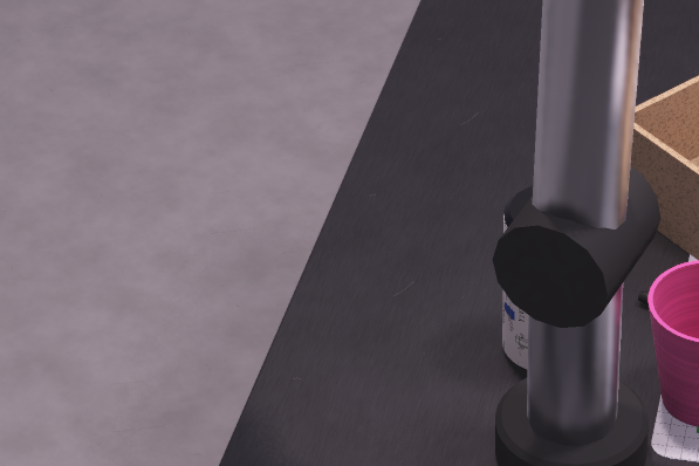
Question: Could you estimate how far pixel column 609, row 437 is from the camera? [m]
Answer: 1.72

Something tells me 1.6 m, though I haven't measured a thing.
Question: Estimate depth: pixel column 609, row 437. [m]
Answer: 1.72

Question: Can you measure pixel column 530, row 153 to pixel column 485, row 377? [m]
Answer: 0.26

